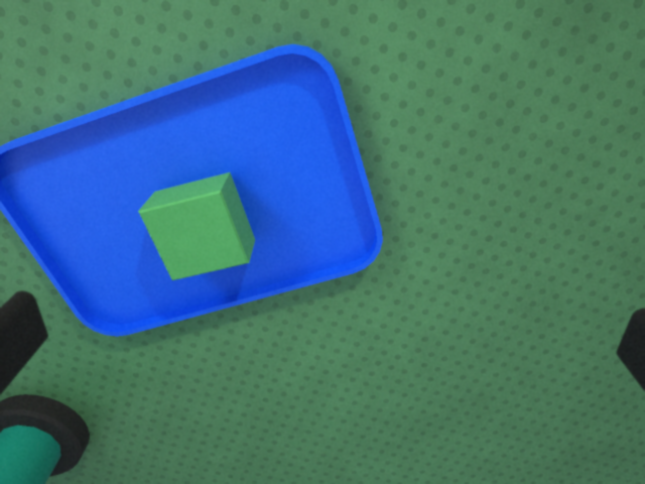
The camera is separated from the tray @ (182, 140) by 30 centimetres.
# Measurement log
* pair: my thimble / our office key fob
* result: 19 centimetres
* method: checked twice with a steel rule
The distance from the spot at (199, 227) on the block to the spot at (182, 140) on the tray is 6 centimetres.
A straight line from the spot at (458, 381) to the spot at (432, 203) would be 18 centimetres long.
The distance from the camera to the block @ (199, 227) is 29 centimetres.
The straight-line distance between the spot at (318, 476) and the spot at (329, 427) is 7 centimetres.
